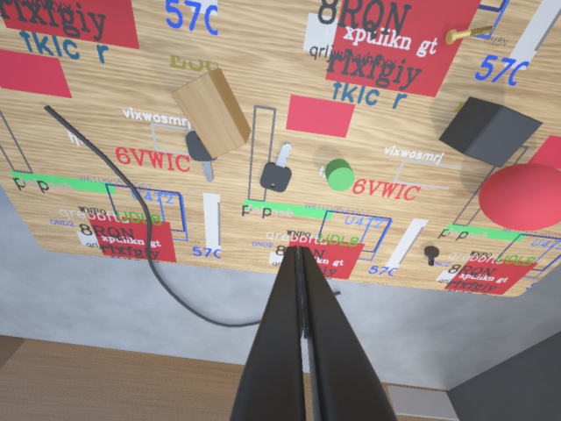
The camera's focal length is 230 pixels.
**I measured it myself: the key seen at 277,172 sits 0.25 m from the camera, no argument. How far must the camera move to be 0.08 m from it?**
0.17 m.

